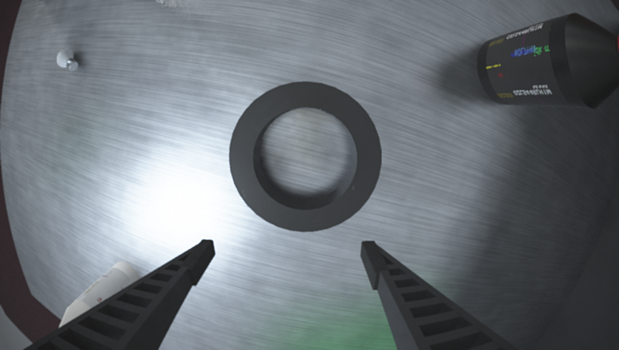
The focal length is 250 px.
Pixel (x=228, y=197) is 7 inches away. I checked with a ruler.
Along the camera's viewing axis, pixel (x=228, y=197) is 7 inches out.
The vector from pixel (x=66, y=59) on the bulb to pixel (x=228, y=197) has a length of 8 inches.
